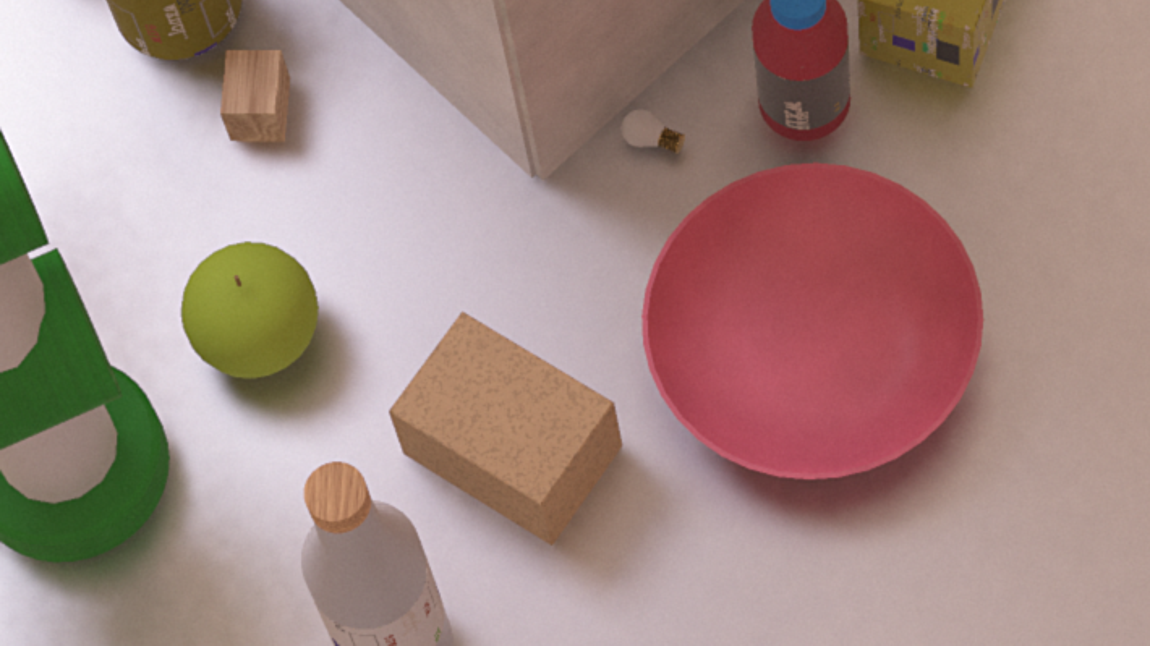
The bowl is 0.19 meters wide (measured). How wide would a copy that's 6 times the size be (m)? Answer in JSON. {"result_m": 1.14}
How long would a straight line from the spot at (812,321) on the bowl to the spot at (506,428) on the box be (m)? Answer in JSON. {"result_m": 0.2}
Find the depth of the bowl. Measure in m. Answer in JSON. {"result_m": 2.12}
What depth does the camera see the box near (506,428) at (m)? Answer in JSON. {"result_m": 2.02}
